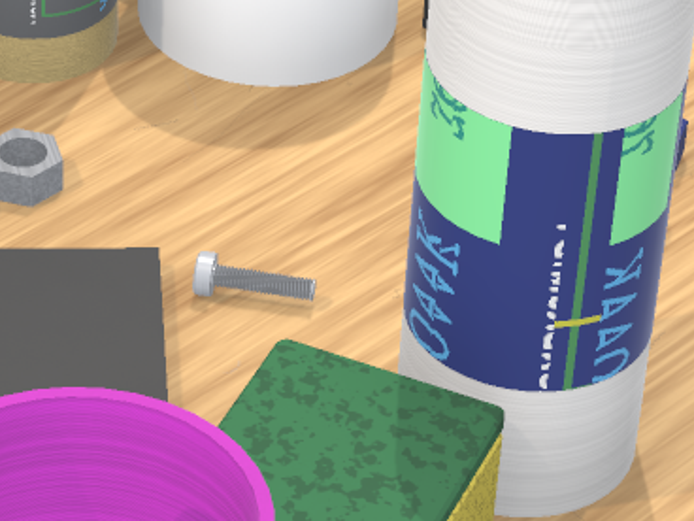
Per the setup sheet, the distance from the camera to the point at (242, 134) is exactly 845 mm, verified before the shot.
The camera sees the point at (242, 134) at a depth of 845 mm.
